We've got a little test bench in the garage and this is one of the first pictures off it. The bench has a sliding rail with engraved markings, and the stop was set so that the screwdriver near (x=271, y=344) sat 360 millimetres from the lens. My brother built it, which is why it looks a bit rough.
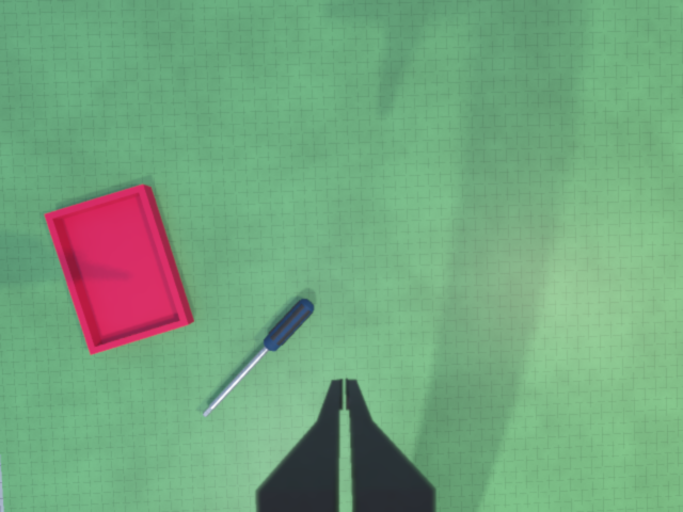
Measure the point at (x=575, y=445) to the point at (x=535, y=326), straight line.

144 millimetres.

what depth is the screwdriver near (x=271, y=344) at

360 millimetres.

